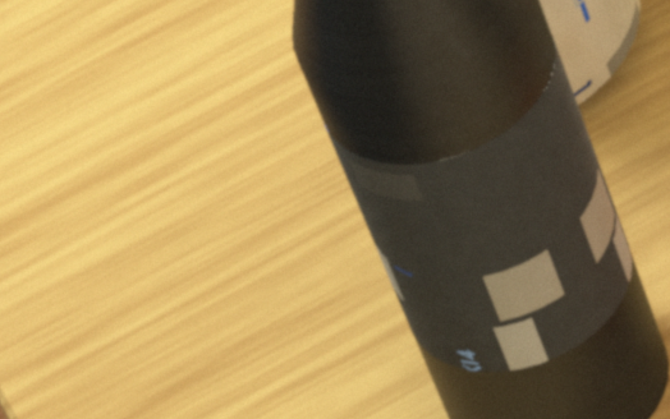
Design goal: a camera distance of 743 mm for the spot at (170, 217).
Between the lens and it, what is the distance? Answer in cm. 118.9 centimetres
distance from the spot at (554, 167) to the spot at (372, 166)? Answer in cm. 4.5 centimetres
